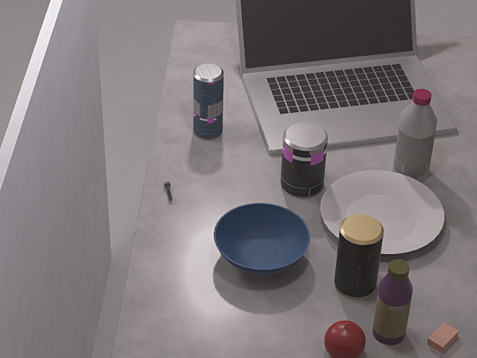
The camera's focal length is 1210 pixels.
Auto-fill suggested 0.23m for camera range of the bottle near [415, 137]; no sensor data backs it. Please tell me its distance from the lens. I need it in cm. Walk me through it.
Real size ≈ 6.1 cm
Edge pixels: (397, 131), (434, 137)
Apparent size = √((434 − 397)² + (137 − 131)²) = 37 px
Depth = focal length × real size ÷ apparent size = 1210 × 6.1 ÷ 37 = 199.5 cm
